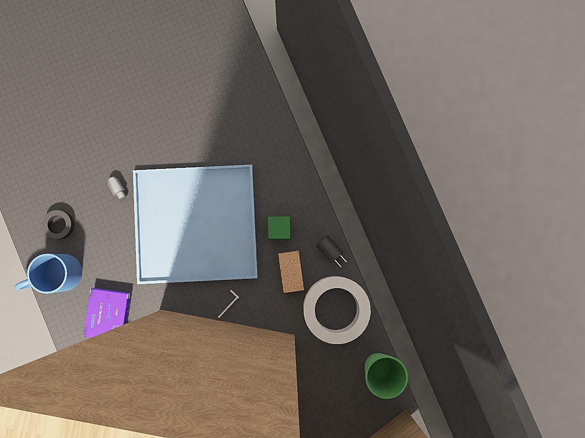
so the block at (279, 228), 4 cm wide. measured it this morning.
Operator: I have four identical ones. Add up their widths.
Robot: 16 cm
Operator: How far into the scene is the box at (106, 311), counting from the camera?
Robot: roughly 122 cm
